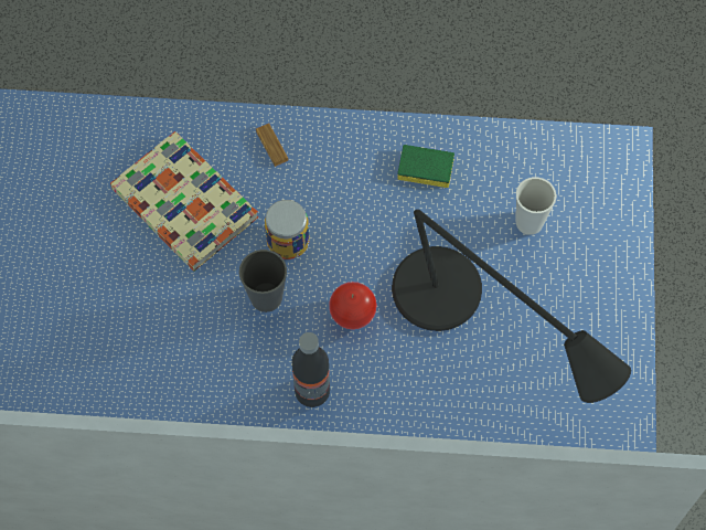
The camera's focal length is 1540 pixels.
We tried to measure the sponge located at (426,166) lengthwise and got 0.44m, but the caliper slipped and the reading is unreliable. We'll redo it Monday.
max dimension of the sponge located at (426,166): 0.09m
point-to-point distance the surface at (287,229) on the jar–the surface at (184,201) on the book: 0.22m
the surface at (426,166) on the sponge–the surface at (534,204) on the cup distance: 0.2m
